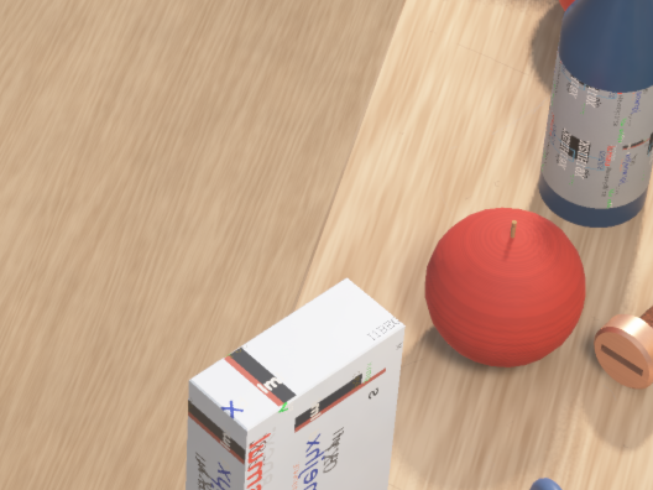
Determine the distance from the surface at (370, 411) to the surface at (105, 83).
Roughly 1.34 meters in a straight line.
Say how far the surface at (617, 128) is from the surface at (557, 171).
Approximately 0.05 meters.
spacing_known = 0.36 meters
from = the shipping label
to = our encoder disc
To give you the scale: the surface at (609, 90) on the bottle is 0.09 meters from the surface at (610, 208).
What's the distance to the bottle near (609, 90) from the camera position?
The depth is 1.63 meters.
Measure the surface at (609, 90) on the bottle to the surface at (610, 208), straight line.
Based on your figure, 0.09 meters.
